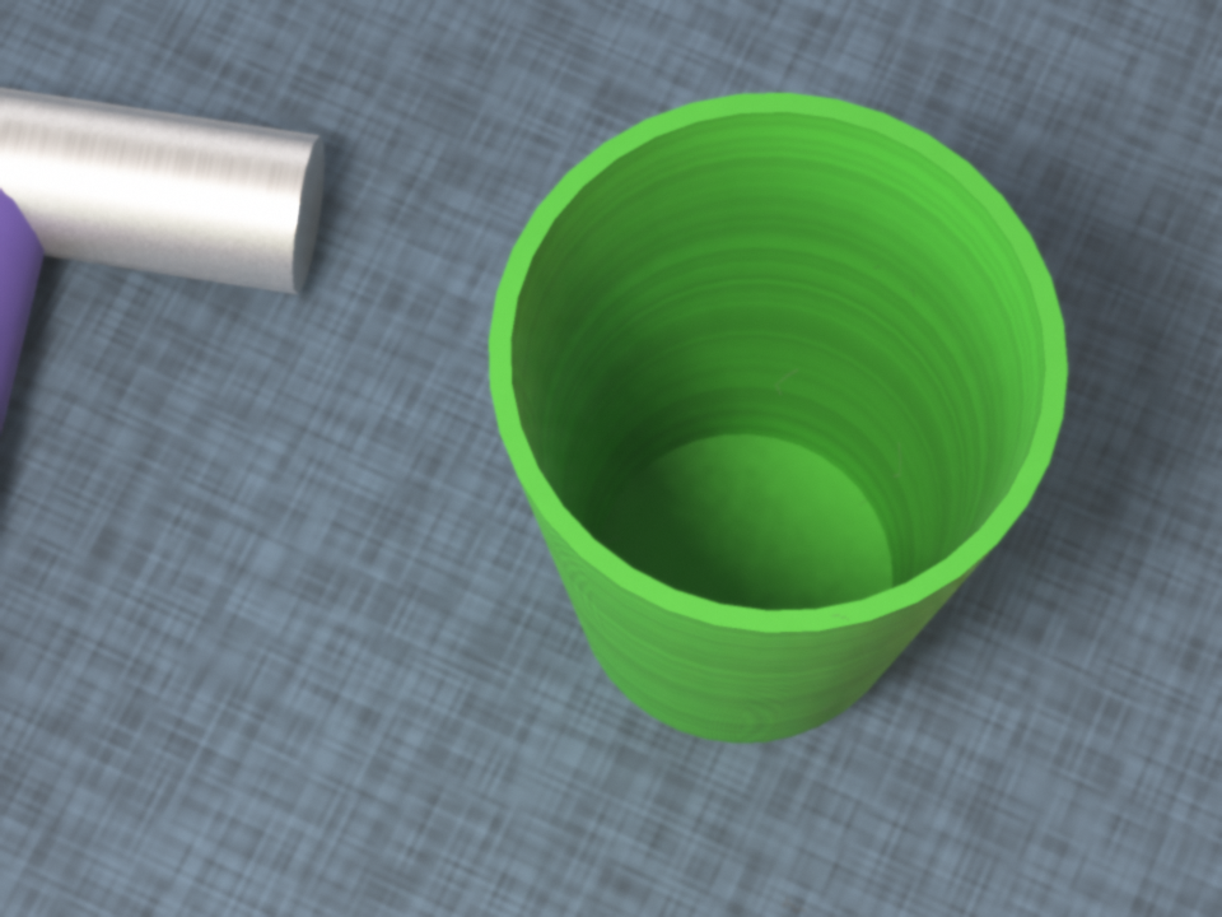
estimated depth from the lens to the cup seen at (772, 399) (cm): 53.6
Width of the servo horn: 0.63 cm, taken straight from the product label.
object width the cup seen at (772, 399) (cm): 7.8
